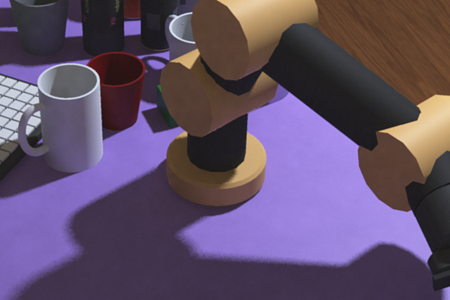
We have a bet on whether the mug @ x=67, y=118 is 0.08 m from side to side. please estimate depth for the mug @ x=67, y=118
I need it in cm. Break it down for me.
Physical span ≈ 9.9 cm
Edge pixels: (19, 120), (100, 116)
Span in the image = √((100 - 19)² + (120 - 116)²) = 81 px
Focal length ≈ 1090 px
Depth = focal length · physical span / span in the image = 1090 · 9.9 / 81 = 133.2 cm
